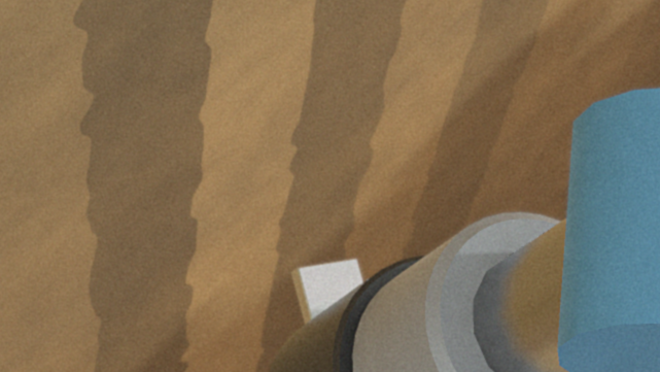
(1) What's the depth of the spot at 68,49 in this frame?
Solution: approx. 0.76 m
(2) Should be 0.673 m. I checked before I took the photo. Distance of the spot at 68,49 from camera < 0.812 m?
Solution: yes
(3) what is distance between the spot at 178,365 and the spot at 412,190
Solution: approx. 0.15 m
